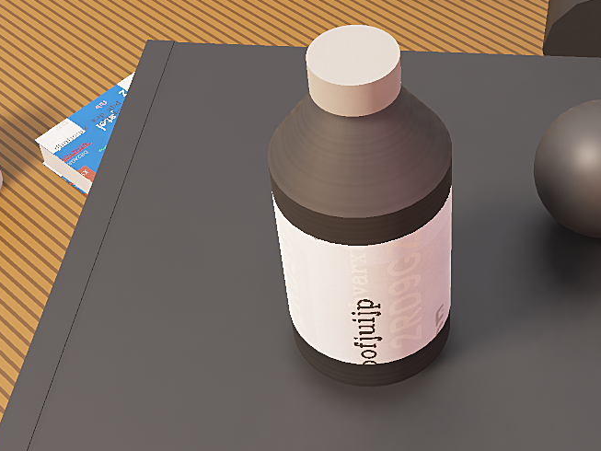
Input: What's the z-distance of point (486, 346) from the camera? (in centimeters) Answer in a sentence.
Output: The distance between the lens and point (486, 346) is 46.3 cm.
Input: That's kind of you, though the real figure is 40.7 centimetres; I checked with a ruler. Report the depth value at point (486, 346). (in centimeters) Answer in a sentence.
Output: The distance between the lens and point (486, 346) is 40.7 cm.
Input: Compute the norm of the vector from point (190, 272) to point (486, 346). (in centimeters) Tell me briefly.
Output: Straight-line distance, point (190, 272) to point (486, 346): 11.3 cm.
